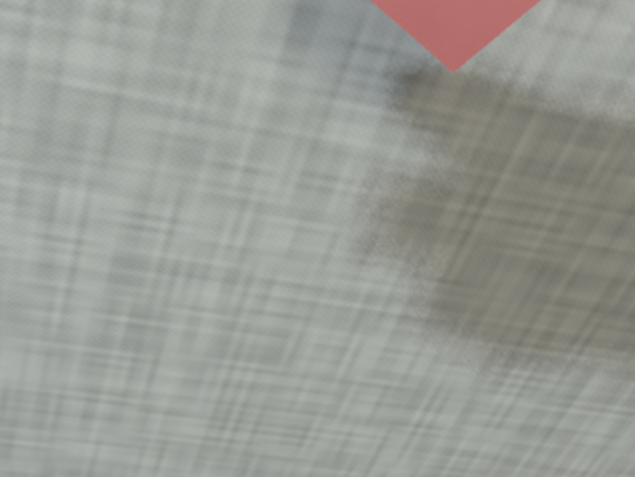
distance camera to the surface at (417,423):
33.7 cm
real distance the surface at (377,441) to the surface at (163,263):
10.7 cm
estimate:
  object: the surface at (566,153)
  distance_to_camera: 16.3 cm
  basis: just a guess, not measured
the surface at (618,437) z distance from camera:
35.2 cm
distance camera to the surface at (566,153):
26.5 cm
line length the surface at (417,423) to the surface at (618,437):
7.1 cm
